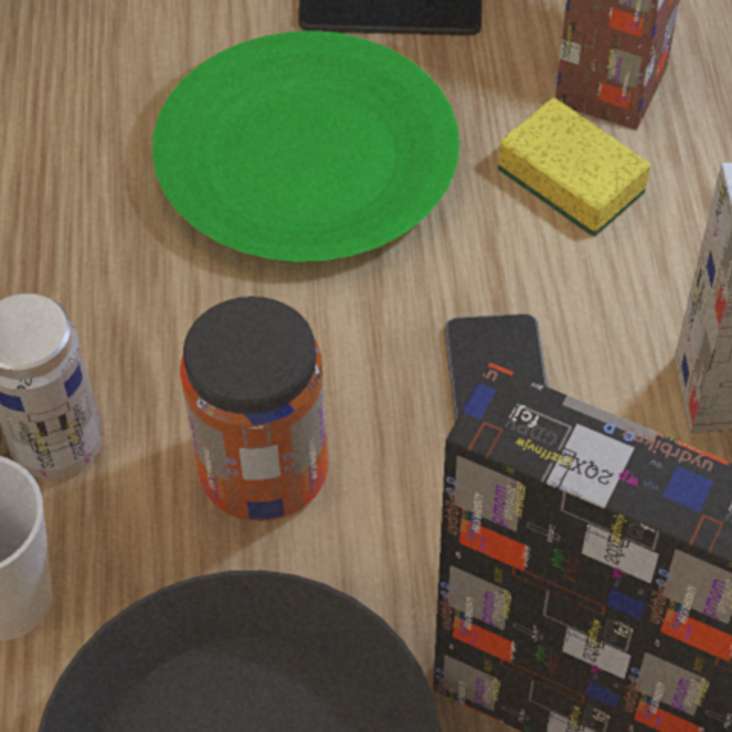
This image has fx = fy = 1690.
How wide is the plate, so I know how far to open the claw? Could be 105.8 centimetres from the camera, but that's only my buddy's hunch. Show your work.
Distance ≈ 129.6 cm
Endpoints: (153, 145), (459, 145)
Size in pixels = 459 − 153 = 306 px
Actual size = distance × size in pixels / focal length = 129.6 × 306 / 1690 = 23.5 cm
